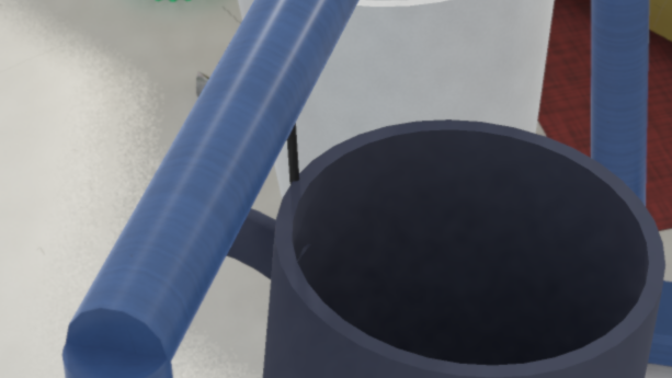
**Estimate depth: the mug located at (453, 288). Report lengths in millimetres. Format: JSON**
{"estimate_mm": 580}

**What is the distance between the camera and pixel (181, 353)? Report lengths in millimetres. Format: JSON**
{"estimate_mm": 921}

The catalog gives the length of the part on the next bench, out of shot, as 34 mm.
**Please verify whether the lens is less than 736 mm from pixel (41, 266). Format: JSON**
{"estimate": false}

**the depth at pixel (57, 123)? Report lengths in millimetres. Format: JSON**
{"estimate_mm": 1023}

